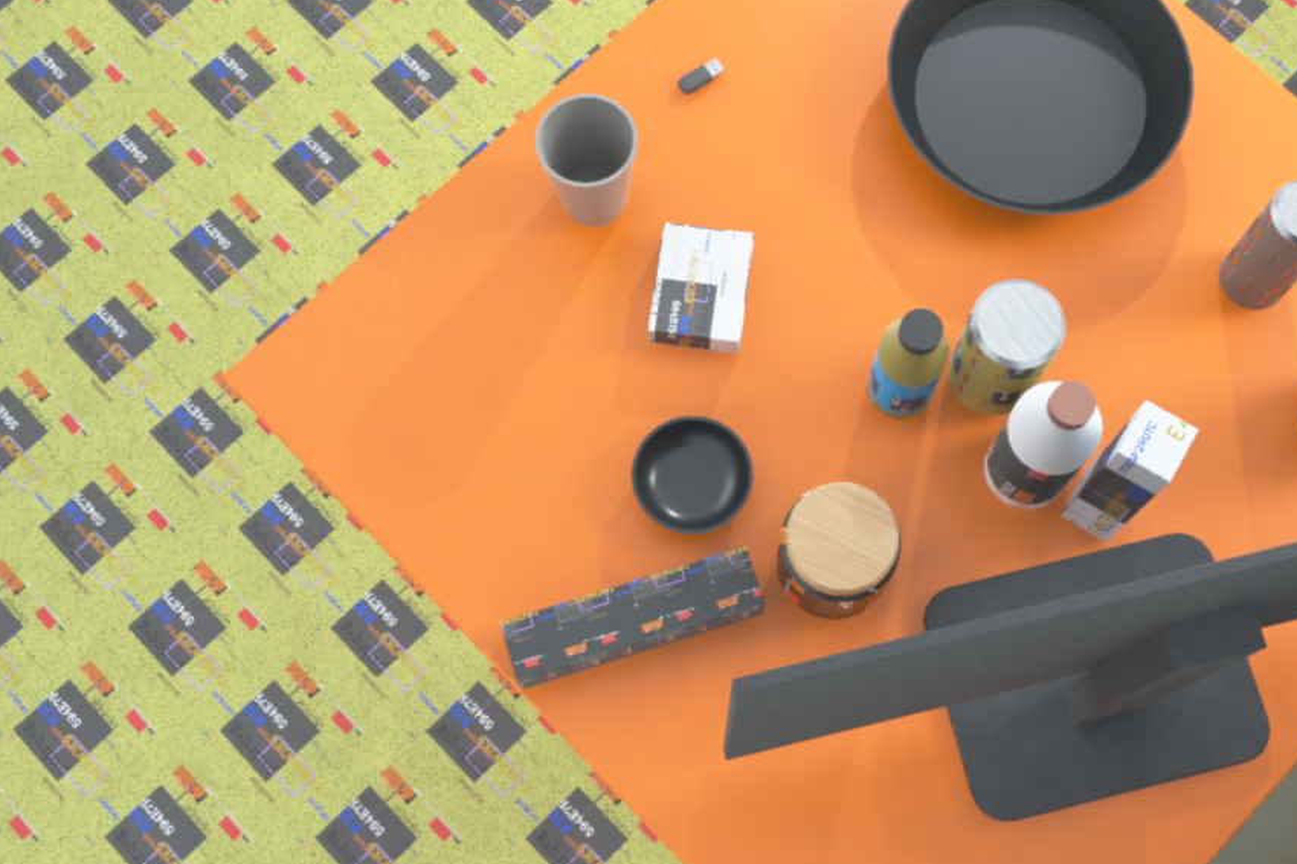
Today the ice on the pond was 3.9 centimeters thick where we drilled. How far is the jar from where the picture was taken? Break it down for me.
Actual size ≈ 8.3 cm
Edges: (777, 551), (899, 551)
Apparent size = 899 − 777 = 122 px
Focal length ≈ 1680 px
Distance = focal length × actual size ÷ apparent size = 1680 × 8.3 ÷ 122 = 114.3 cm
